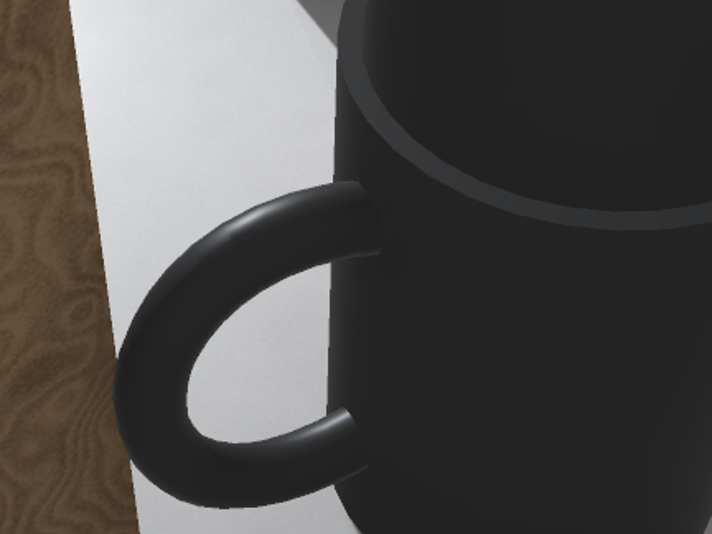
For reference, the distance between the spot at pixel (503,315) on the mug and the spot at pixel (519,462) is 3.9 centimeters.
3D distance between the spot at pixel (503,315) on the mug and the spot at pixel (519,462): 3.9 centimeters
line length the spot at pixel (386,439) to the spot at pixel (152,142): 14.3 centimeters
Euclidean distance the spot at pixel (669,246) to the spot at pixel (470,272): 3.2 centimeters
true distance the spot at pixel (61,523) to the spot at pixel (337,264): 7.2 centimeters
